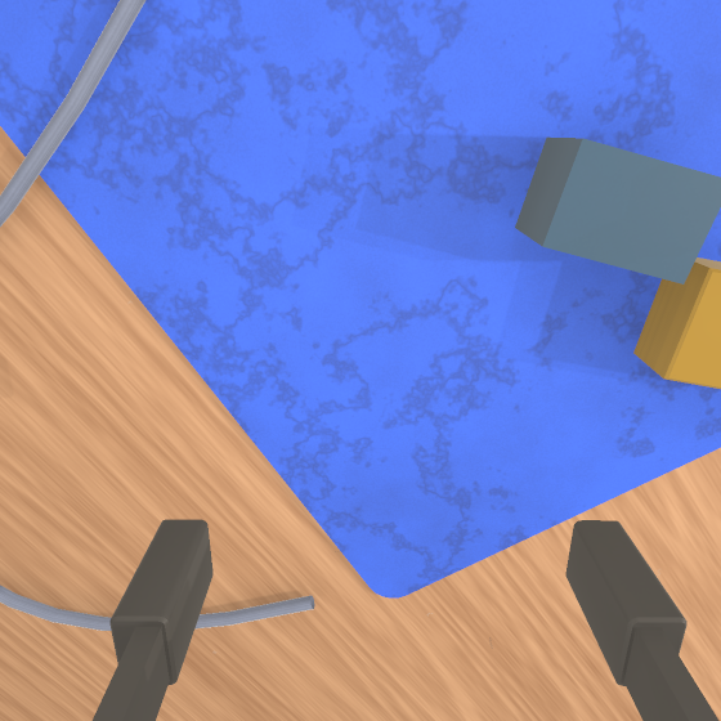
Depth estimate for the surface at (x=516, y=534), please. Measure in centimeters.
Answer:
Maybe 23.9 centimetres.
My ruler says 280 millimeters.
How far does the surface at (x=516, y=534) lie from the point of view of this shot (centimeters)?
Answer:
28 centimetres, going by the figure you gave.
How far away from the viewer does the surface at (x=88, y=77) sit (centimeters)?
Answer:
The depth is 20.4 centimetres.
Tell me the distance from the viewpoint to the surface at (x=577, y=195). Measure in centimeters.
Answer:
18.2 centimetres.
